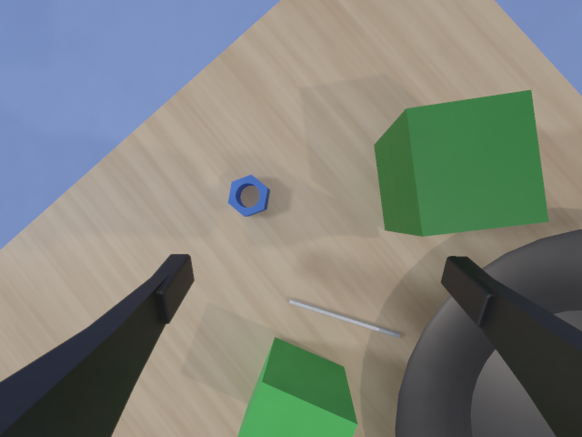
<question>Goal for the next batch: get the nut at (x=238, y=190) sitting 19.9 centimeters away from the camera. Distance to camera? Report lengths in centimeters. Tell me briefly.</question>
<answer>The camera is 14.3 centimeters from the nut at (x=238, y=190).</answer>
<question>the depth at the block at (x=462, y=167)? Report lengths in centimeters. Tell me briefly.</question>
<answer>Somewhere near 9.5 centimeters.</answer>
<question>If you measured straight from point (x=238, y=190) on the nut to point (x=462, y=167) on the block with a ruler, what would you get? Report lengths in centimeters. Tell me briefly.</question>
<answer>Approximately 10.1 centimeters.</answer>
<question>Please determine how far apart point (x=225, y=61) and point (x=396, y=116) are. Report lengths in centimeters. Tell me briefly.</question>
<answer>I'd say 10 centimeters.</answer>
